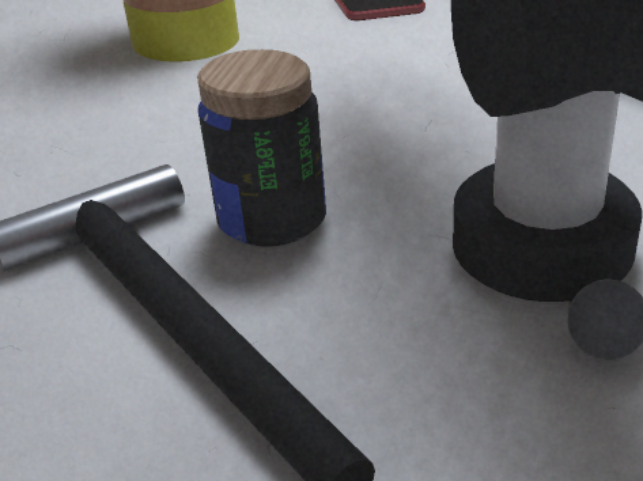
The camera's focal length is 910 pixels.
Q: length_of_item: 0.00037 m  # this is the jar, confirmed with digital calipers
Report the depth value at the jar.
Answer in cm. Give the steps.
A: 0.00037 m can't be right, so I'll go by the picture.
Physical size ≈ 10.9 cm
Endpoints: (252, 49), (269, 245)
Apparent size = √((269 − 252)² + (245 − 49)²) = 197 px
Distance = focal length × physical size / apparent size = 910 × 10.9 / 197 = 50.4 cm
